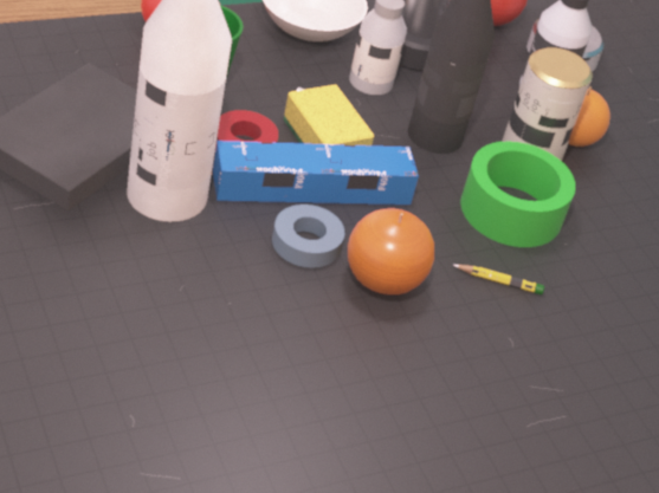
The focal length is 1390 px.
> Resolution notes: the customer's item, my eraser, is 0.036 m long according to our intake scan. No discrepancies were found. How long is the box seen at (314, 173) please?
0.2 m.
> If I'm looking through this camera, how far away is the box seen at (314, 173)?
1.34 m.
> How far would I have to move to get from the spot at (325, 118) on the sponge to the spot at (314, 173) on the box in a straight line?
0.09 m.
